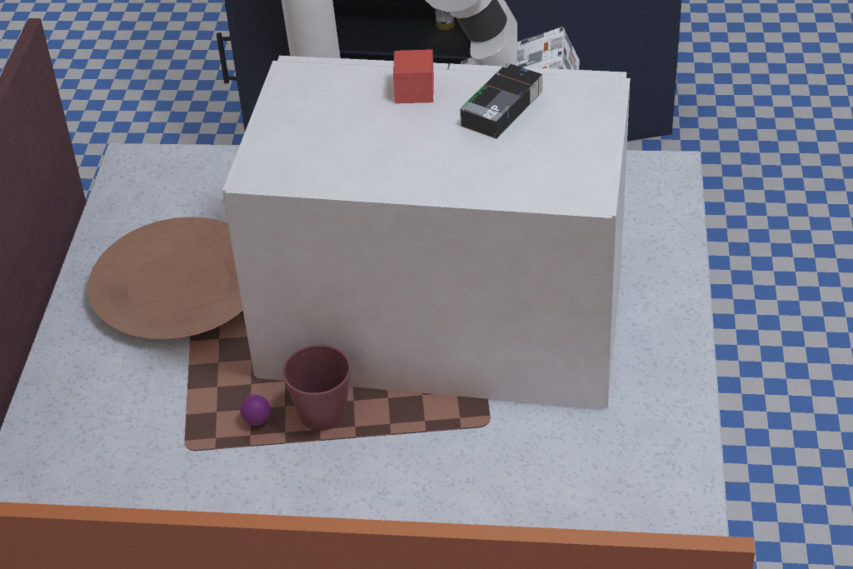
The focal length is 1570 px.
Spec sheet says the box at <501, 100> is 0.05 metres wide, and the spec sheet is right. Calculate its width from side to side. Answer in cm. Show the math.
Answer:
Real span ≈ 5.0 cm (as stated)
Answer: 5.0 cm
